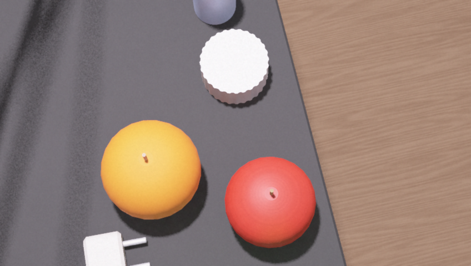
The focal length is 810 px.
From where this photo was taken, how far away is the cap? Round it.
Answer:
roughly 62 centimetres
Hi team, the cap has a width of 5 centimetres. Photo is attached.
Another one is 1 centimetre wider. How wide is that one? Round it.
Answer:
6 centimetres
